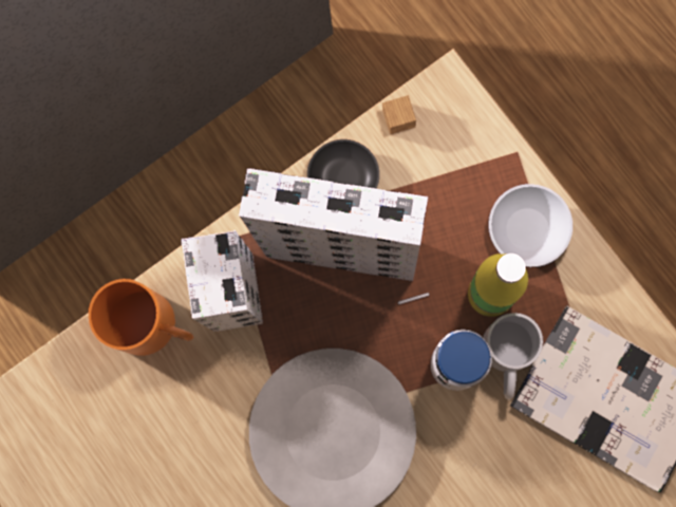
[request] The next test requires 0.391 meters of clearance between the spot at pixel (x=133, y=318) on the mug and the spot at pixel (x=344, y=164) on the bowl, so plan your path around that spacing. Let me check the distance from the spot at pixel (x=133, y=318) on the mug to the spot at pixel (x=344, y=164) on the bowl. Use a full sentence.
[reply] The Euclidean distance from the spot at pixel (x=133, y=318) on the mug to the spot at pixel (x=344, y=164) on the bowl measures 0.339 meters.
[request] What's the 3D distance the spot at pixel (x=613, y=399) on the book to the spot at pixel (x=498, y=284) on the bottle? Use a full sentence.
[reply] Taking depth into account, the spot at pixel (x=613, y=399) on the book and the spot at pixel (x=498, y=284) on the bottle are 0.261 meters apart.
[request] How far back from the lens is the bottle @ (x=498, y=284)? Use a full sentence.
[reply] The camera sees the bottle @ (x=498, y=284) at a depth of 1.262 meters.
